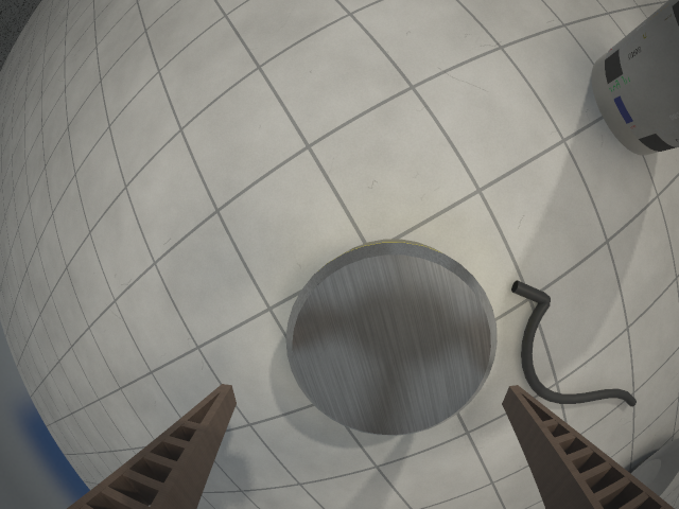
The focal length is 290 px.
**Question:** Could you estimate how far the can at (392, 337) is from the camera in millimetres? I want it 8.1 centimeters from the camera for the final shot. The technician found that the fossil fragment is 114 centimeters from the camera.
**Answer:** 102 millimeters

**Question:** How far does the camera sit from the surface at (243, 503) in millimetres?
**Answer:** 174 millimeters

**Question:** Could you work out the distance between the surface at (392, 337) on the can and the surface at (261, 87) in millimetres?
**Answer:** 140 millimeters

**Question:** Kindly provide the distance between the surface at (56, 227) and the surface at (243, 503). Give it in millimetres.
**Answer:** 300 millimeters

